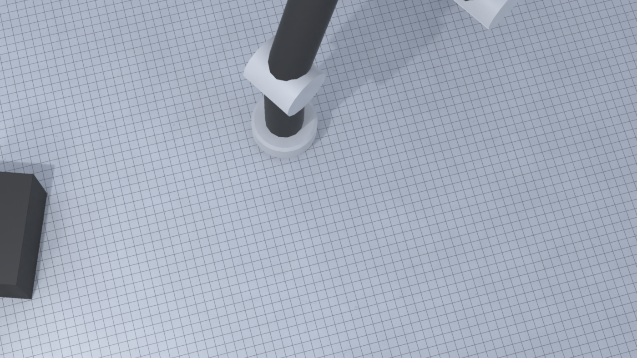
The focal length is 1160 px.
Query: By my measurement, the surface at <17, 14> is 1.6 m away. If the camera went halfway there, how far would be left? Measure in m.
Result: 0.8
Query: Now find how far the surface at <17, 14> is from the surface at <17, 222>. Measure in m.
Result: 0.3
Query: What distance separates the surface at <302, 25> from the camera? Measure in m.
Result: 1.3
